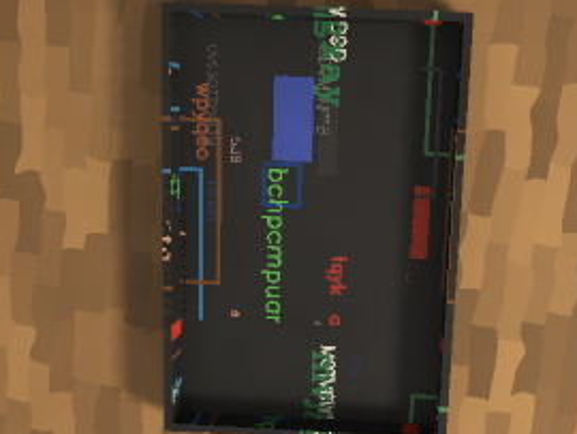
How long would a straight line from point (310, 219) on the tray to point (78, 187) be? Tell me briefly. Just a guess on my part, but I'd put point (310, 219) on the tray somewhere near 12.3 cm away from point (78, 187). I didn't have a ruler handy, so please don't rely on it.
roughly 10.3 cm

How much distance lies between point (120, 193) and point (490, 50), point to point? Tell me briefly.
Just about 16.9 cm.

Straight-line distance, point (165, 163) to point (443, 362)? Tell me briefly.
Somewhere around 14.2 cm.

